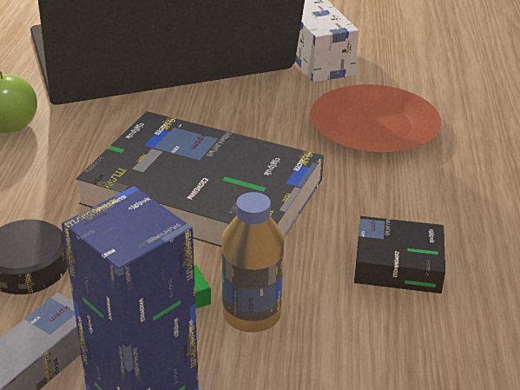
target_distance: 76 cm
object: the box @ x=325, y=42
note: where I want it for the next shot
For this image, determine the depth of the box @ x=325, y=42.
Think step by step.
Actual size ≈ 8.2 cm
Endpoints: (299, 37), (357, 43)
Size in the image = sqrt((357 - 299)^2 + (43 - 37)^2) = 58 px
Focal length ≈ 850 px
Depth = focal length * actual size / size in the image = 850 * 8.2 / 58 = 120.2 cm
